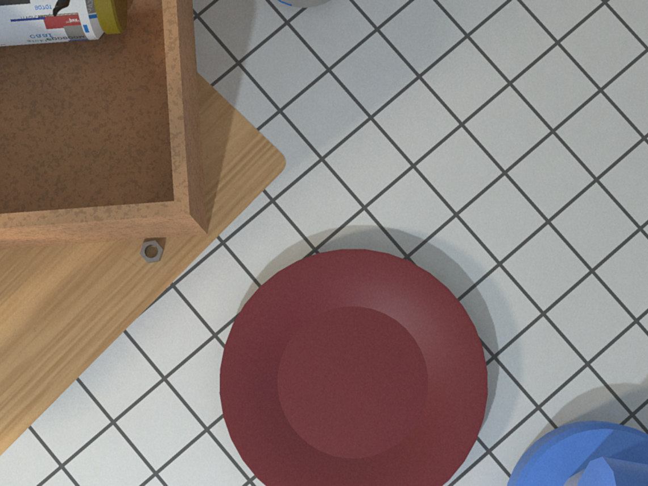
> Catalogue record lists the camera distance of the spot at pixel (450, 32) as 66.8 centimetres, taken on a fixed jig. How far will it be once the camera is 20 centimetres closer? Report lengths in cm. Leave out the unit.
46.8
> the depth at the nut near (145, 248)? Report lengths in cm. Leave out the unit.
64.3
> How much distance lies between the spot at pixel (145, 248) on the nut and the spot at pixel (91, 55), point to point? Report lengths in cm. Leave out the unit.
13.3
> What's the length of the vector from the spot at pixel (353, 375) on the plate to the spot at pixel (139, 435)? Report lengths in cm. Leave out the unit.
14
